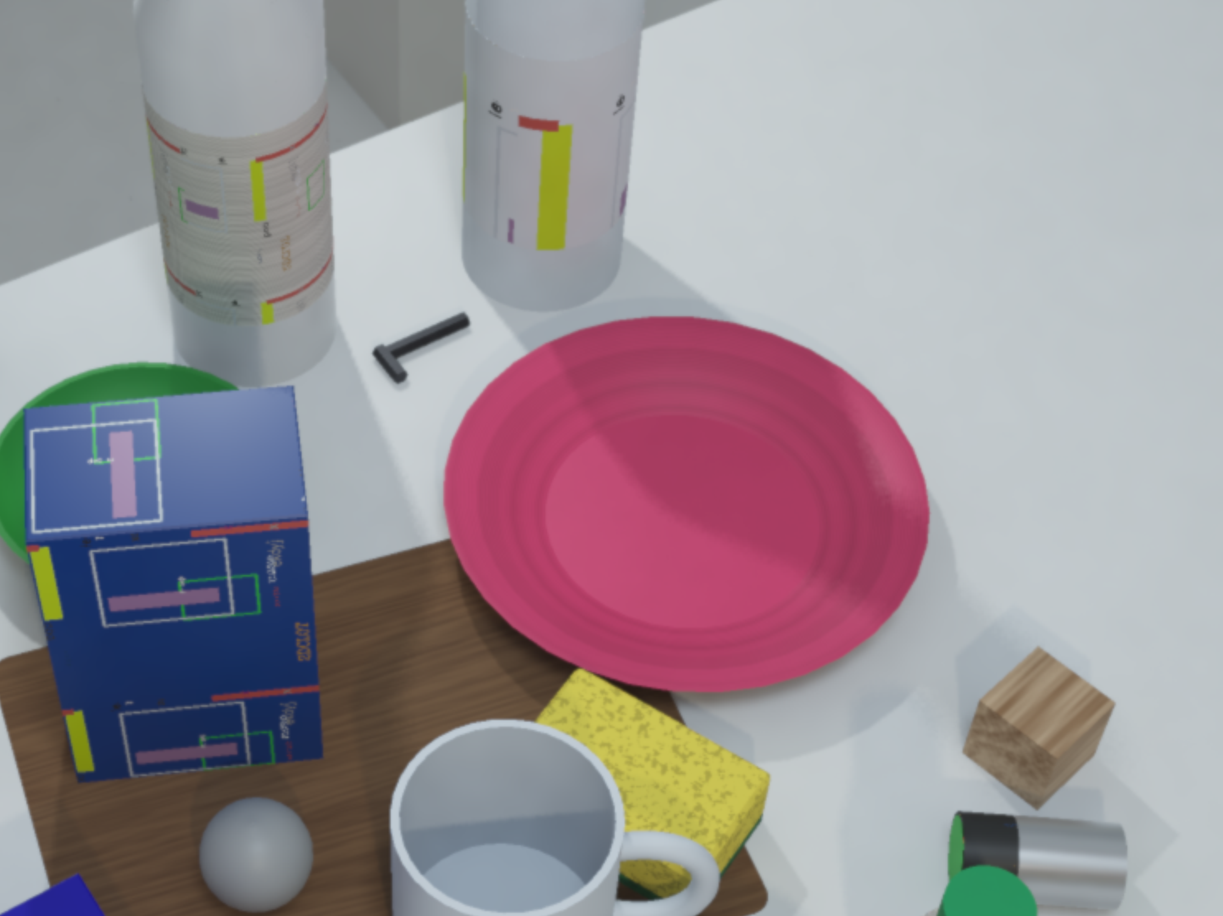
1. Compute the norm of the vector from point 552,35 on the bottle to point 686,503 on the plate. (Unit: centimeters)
about 20.7 cm
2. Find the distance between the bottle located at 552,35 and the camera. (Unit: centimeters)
about 95.5 cm
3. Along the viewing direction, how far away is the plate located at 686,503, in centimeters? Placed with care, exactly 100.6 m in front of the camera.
About 100.6 cm, going by the photo. Is 100.6 m a typo?
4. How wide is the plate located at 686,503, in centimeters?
about 20.5 cm
